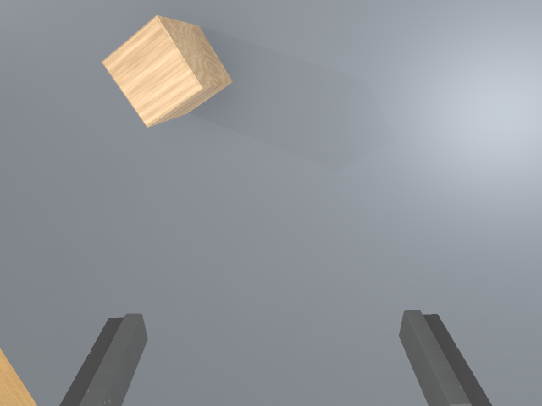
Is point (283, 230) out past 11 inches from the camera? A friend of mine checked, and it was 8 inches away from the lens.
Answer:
nope
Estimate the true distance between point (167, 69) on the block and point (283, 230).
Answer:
approximately 4 inches
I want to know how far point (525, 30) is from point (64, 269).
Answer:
approximately 12 inches
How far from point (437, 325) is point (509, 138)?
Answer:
approximately 5 inches
